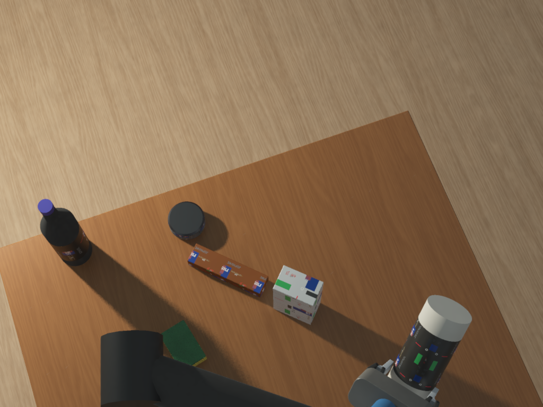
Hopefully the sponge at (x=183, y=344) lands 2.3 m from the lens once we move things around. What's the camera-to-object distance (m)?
2.05
